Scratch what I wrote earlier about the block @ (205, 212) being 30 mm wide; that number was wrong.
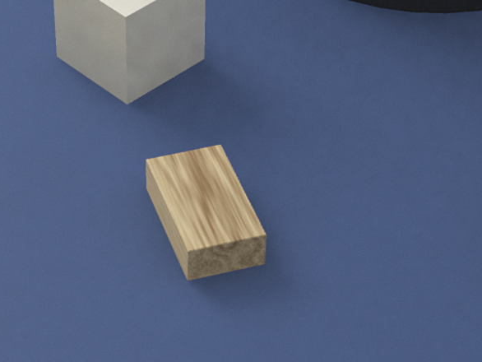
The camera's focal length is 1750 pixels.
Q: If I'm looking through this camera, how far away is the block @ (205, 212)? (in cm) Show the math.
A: Actual size: about 3.9 cm
Edge pixels: (164, 229), (245, 194)
Size in pixels = sqrt((245 - 164)^2 + (229 - 194)^2) = 88 px
Depth = focal length * actual size / size in pixels = 1750 * 3.9 / 88 = 77.6 cm
